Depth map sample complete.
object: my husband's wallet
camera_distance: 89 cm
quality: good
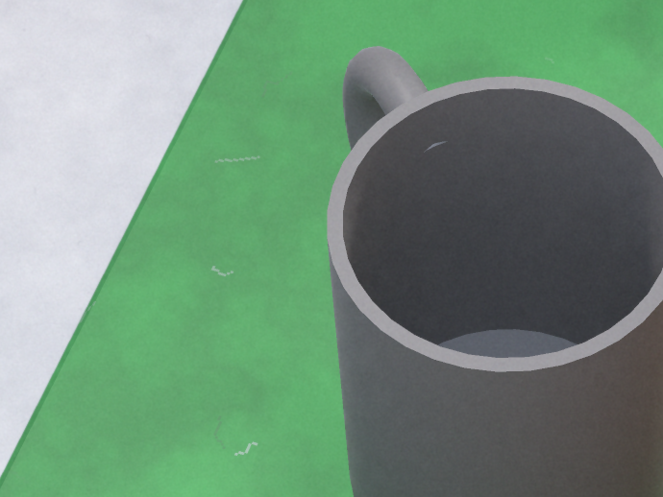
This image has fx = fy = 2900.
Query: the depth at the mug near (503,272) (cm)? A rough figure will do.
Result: 62
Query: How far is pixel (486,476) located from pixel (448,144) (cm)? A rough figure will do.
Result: 7
